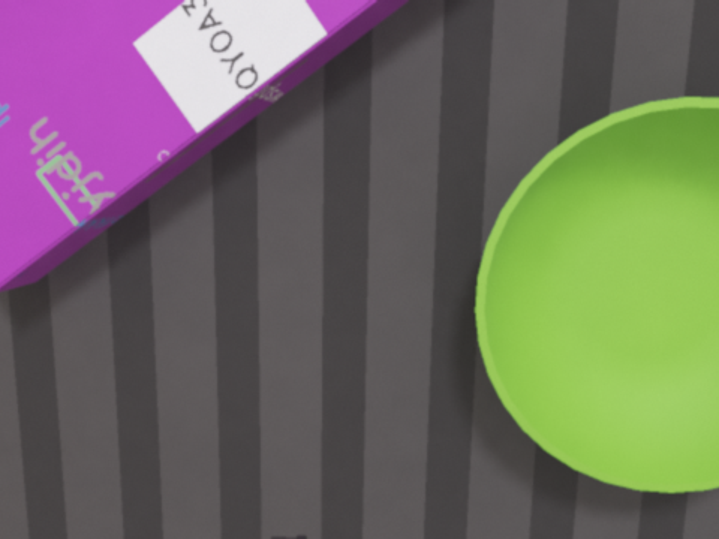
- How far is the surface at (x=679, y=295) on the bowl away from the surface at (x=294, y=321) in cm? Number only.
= 15.1
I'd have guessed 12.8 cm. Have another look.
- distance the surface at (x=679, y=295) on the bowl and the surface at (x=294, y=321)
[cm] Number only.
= 15.1
